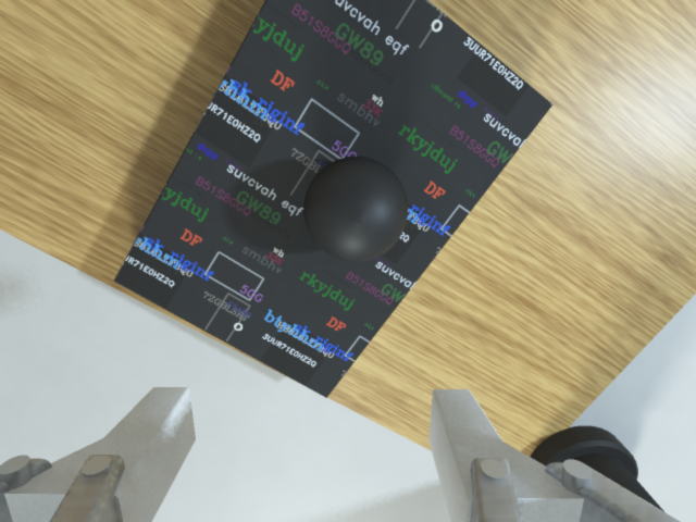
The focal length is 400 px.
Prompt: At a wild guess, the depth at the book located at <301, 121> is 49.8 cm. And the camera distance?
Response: The z-distance from the camera to the book located at <301, 121> is 22.8 cm.

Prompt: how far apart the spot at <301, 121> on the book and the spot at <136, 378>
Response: From the spot at <301, 121> on the book to the spot at <136, 378> it is 24.2 cm.

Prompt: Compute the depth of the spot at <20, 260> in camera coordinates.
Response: Along the camera's viewing axis, the spot at <20, 260> is 28.3 cm out.

